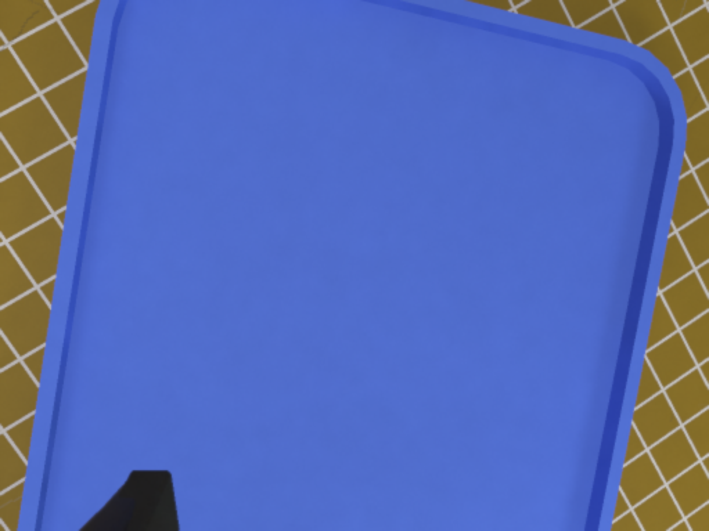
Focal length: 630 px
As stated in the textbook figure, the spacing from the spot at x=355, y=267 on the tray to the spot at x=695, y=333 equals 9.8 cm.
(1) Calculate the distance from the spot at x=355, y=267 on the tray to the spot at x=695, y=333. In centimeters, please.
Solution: 9.8
